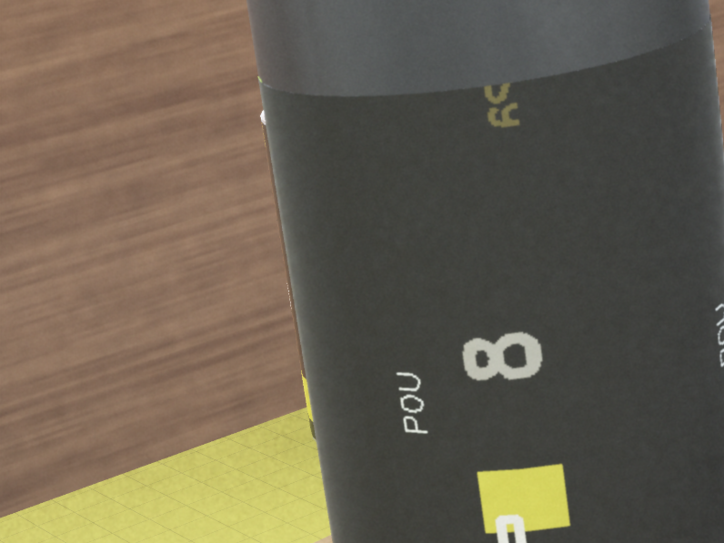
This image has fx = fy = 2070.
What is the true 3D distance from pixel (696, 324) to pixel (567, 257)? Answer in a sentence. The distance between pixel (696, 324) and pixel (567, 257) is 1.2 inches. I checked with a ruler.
I get 1.2 inches.
